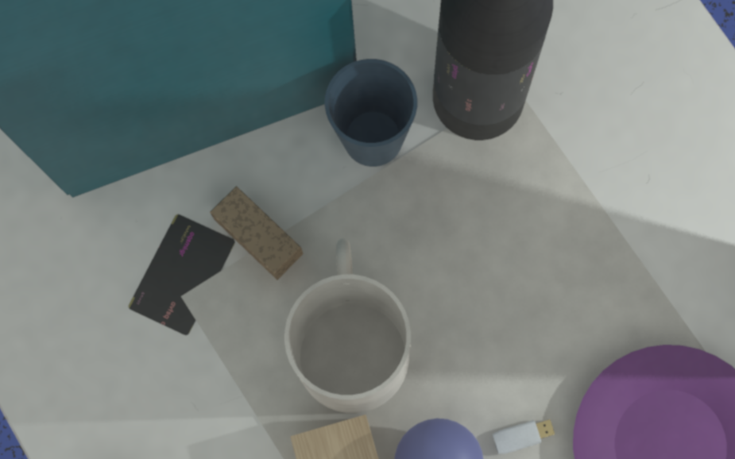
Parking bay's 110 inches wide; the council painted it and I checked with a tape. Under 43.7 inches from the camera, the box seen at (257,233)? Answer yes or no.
yes

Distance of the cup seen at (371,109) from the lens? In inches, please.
39.1

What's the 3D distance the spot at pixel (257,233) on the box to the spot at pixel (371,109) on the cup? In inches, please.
5.6

